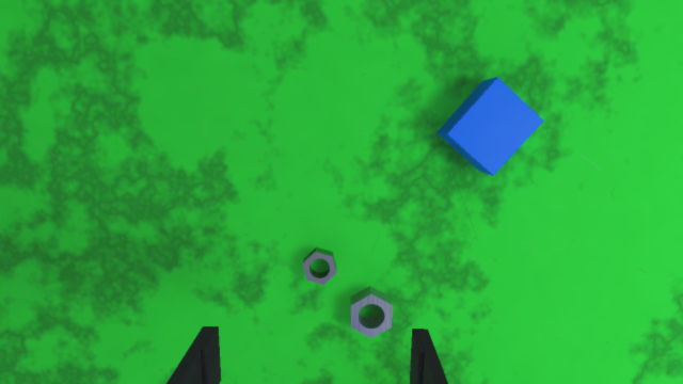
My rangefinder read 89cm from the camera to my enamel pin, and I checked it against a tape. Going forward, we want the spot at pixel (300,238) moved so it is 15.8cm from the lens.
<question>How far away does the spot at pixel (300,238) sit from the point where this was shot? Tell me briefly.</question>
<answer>The spot at pixel (300,238) is at a depth of 27.4cm.</answer>
